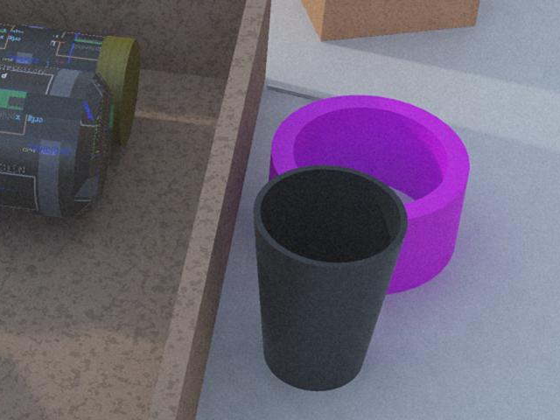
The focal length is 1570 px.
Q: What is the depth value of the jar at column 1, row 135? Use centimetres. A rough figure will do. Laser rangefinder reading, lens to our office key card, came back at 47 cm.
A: 73 cm
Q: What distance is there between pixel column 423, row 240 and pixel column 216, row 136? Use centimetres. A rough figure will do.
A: 11 cm
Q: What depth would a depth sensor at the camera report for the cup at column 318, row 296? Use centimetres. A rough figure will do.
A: 66 cm
